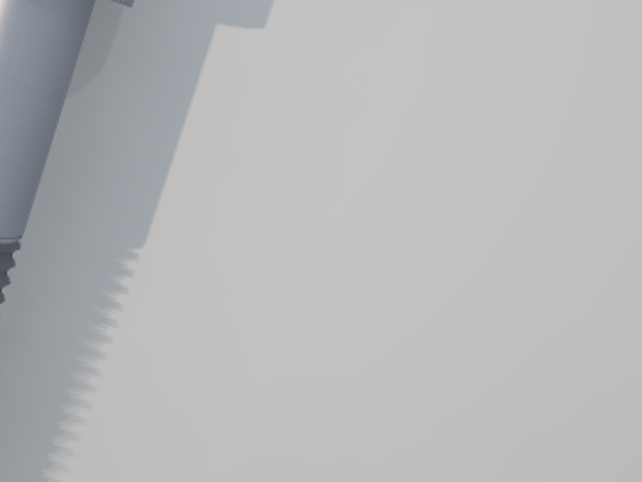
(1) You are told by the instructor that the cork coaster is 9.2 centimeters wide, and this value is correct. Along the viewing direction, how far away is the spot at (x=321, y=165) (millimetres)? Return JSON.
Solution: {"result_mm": 146}
